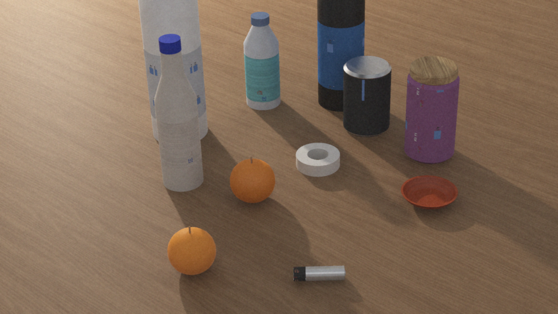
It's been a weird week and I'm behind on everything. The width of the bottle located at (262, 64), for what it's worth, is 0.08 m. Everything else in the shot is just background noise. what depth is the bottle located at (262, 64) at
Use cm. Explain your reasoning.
Real size = 8.0 cm (as stated)
Opposite edges: (244, 61), (279, 60)
Size in pixels = sqrt((279 - 244)^2 + (61 - 60)^2) = 35 px
Focal length ≈ 980 px
Distance = focal length * real size / size in pixels = 980 * 8.0 / 35 = 224.0 cm
